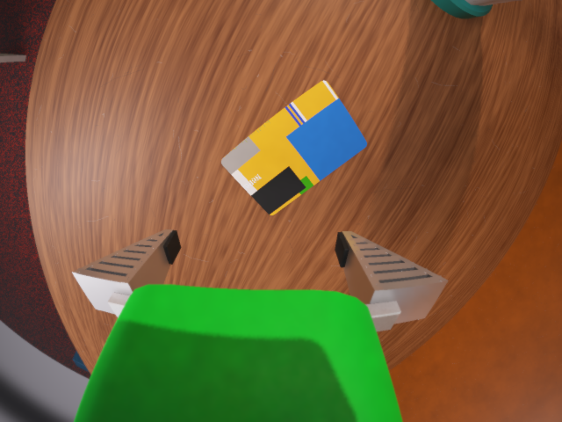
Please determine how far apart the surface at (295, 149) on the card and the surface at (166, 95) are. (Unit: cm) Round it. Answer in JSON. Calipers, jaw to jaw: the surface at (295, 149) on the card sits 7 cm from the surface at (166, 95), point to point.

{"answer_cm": 7}

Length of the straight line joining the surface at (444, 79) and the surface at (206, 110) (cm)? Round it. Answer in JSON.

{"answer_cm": 13}

